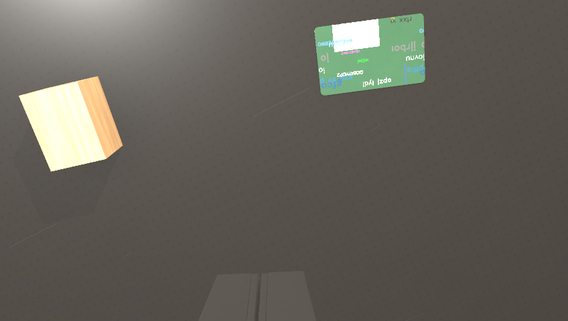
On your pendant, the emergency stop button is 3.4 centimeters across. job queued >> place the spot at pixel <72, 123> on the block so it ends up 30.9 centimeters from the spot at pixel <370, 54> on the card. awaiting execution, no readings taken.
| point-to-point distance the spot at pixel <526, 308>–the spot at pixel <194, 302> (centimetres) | 32.8 |
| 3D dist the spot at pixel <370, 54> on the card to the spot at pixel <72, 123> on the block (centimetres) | 23.3 |
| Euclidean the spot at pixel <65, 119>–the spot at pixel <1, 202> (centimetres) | 12.3 |
